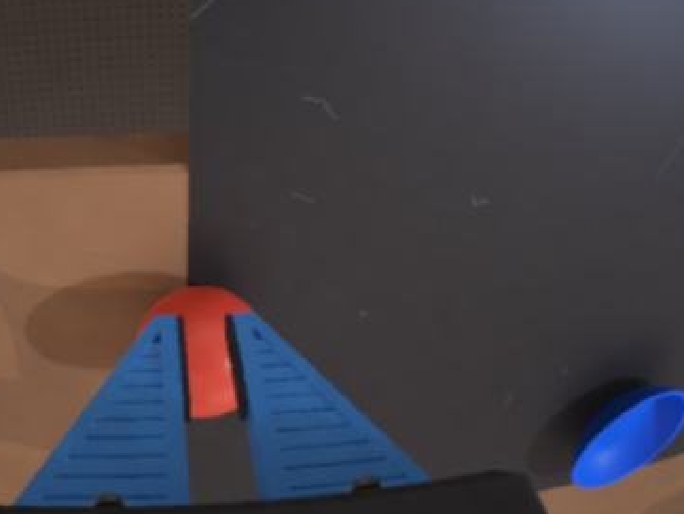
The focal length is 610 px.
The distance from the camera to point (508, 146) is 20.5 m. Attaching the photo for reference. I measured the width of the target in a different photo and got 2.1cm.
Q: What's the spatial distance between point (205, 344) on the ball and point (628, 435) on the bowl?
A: approximately 29.1cm
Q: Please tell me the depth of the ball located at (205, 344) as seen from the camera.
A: approximately 17.3cm
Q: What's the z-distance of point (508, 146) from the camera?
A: Roughly 20.5cm. The 20.5 m figure must have the wrong number or unit.
